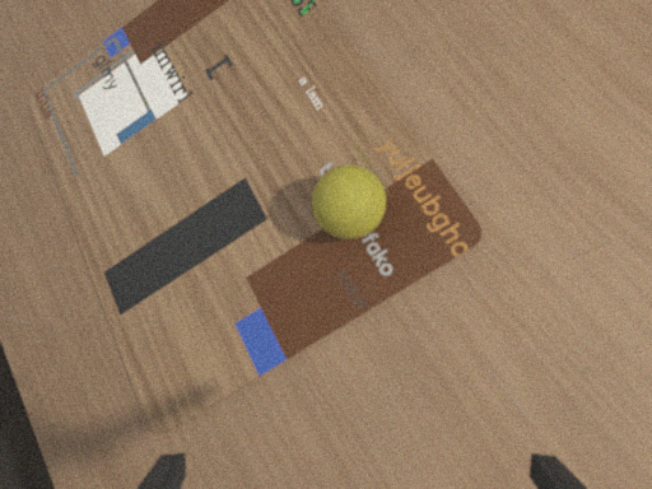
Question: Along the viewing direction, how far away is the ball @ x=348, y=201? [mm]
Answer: ~251 millimeters.

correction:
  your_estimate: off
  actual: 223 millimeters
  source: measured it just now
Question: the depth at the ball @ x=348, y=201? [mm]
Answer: 223 millimeters.

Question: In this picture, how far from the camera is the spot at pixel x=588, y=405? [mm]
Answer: ~213 millimeters.

